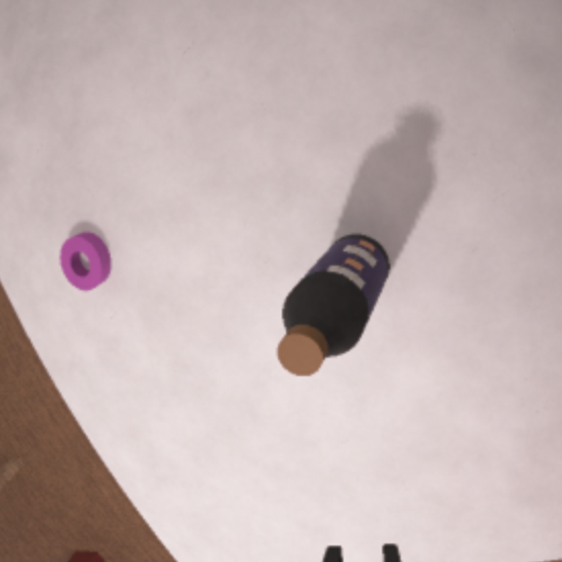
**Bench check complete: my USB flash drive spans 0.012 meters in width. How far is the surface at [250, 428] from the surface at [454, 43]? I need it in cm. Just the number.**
46.7

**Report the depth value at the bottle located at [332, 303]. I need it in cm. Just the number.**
32.6

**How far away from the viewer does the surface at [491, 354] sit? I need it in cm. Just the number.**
44.1

